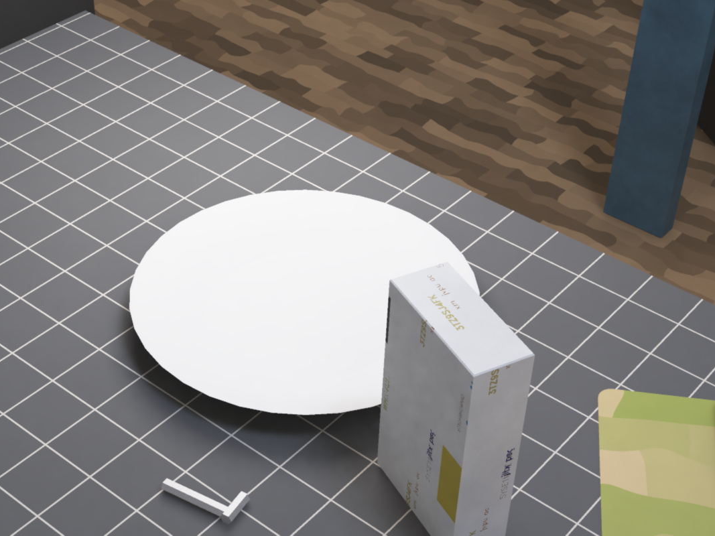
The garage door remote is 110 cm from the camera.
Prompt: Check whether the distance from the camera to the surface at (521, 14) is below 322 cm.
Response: Yes.

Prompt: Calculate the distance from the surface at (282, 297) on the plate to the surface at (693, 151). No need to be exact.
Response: About 161 cm.

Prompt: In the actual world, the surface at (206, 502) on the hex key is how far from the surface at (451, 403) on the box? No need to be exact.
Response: About 18 cm.

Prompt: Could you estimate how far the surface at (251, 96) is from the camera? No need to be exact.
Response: About 117 cm.

